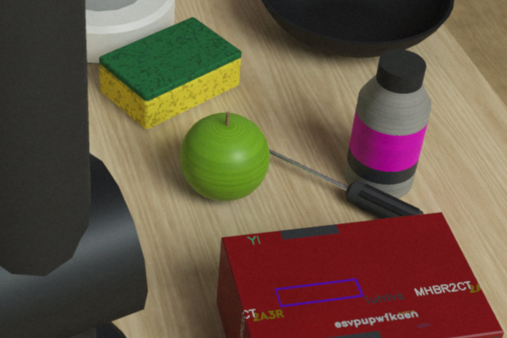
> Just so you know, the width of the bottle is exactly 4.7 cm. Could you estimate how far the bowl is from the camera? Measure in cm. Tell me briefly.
The camera is 86.8 cm from the bowl.
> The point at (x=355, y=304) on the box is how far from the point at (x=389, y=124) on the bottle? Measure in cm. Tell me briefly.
14.8 cm
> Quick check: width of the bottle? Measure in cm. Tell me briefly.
Based on your figure, 4.7 cm.
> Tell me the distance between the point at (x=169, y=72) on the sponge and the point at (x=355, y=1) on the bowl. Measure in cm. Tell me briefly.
Straight line: 21.7 cm.
